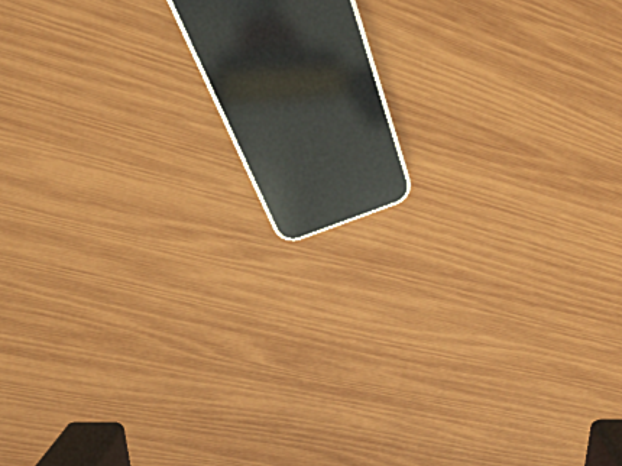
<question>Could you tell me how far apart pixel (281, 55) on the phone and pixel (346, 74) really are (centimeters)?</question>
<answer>3</answer>
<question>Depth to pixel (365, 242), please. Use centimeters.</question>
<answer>29.1</answer>
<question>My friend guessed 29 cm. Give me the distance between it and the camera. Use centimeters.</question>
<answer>29.1</answer>
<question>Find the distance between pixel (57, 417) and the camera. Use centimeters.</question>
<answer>33</answer>
